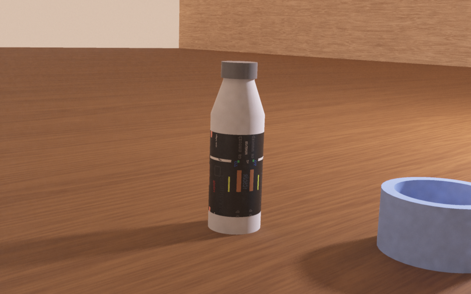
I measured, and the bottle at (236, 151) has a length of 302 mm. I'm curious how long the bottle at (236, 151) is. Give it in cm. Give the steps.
Actual size = 30.2 cm (from the question)
Answer: 30.2 cm
